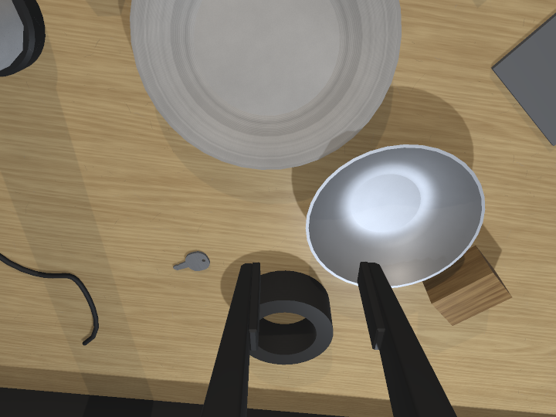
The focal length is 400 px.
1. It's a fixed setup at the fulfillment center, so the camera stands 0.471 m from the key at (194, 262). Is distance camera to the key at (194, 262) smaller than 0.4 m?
no
